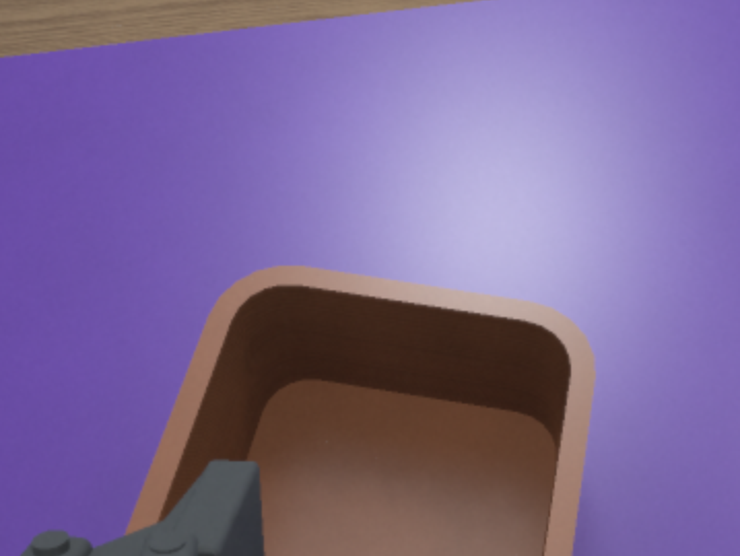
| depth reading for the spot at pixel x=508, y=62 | 32.1 centimetres |
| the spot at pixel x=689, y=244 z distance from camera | 27.9 centimetres |
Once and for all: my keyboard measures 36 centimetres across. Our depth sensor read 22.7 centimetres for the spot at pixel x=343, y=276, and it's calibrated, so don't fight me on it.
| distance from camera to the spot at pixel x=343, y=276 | 22.7 centimetres |
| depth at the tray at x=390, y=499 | 24.1 centimetres |
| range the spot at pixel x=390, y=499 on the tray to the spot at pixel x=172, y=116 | 13.7 centimetres |
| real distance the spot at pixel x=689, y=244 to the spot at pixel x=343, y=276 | 10.5 centimetres |
